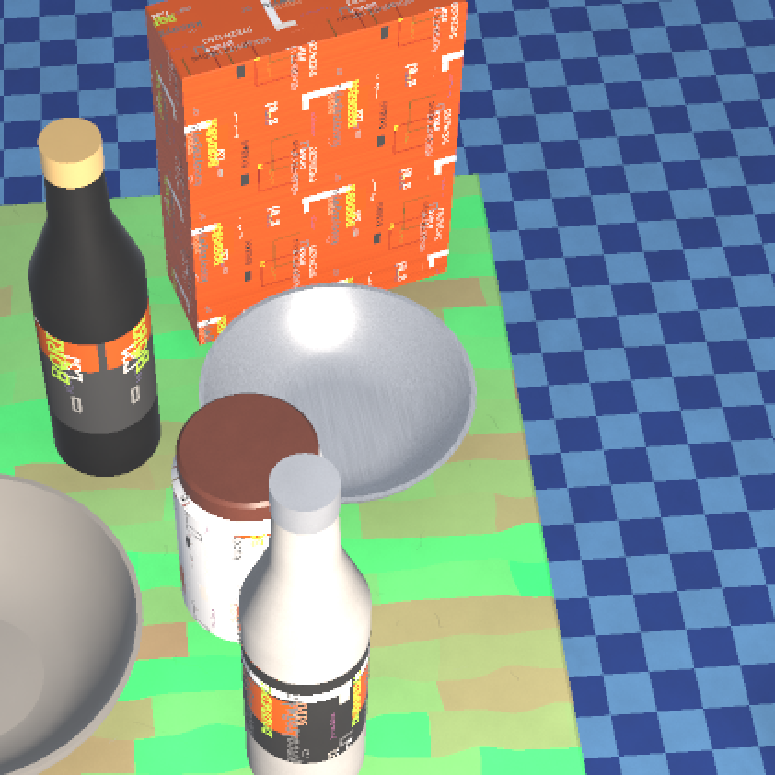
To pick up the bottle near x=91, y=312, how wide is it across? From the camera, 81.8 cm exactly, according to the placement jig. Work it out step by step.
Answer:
Depth = 81.8 cm, as given
Opposite edges: (31, 305), (146, 288)
Apparent span = sqrt((146 - 31)**2 + (305 - 288)**2) = 116 px
Focal length ~ 2140 px
Physical span = depth * apparent span / focal length = 81.8 * 116 / 2140 = 4.4 cm
